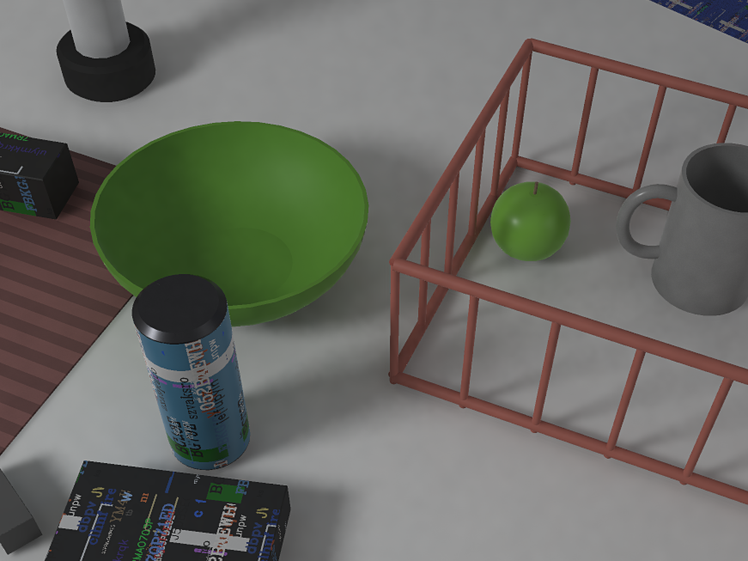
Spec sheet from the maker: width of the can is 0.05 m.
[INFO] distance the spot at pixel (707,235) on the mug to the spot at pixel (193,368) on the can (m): 0.36
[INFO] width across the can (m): 0.05
